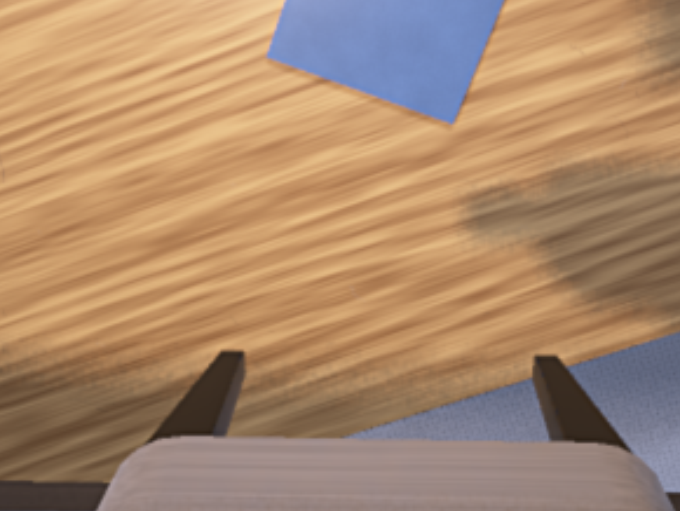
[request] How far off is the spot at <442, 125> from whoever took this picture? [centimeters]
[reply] The depth is 41.6 centimetres.
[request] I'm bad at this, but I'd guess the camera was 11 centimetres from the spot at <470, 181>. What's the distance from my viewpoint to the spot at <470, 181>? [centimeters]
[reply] The camera is 42.9 centimetres from the spot at <470, 181>.
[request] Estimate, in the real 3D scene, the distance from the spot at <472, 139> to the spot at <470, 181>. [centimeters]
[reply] ~2.4 centimetres
